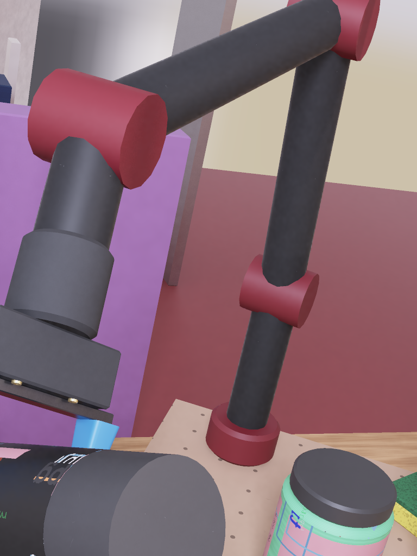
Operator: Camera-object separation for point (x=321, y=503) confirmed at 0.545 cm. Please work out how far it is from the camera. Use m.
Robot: It looks closer to 0.545 m, so I'd double-check that 0.545 cm.
